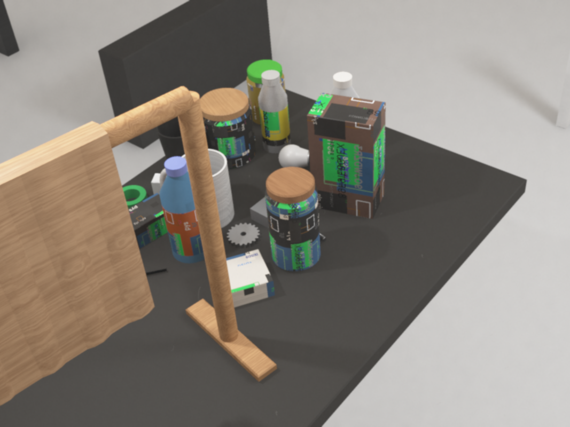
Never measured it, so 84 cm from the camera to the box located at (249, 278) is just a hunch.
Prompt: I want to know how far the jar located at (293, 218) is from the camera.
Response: 106.2 cm

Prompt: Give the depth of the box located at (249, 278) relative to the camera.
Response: 108.9 cm

